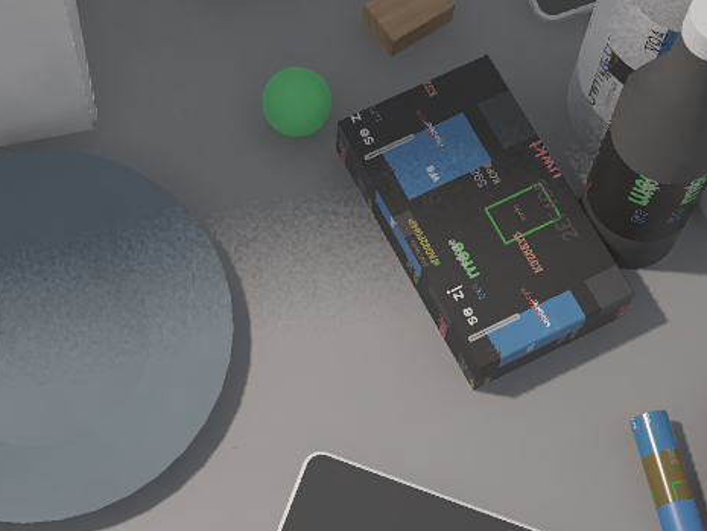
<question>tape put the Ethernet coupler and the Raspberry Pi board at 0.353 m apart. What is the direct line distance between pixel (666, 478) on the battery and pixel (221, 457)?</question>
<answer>0.238 m</answer>
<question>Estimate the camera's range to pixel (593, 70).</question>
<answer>0.937 m</answer>
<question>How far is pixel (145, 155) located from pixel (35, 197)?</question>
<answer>0.069 m</answer>
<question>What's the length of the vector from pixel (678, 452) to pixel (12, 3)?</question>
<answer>0.419 m</answer>
